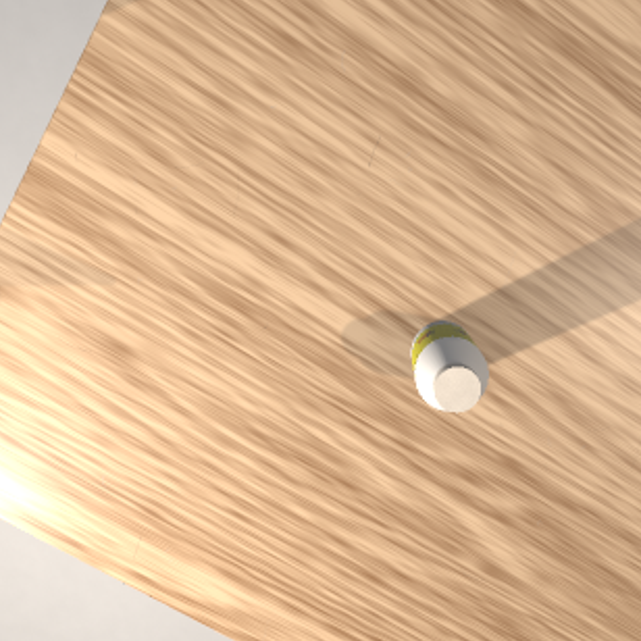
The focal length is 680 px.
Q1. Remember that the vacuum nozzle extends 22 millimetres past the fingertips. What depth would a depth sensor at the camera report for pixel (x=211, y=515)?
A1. Depth: 589 millimetres.

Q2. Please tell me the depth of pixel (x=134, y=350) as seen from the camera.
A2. About 574 millimetres from the camera.

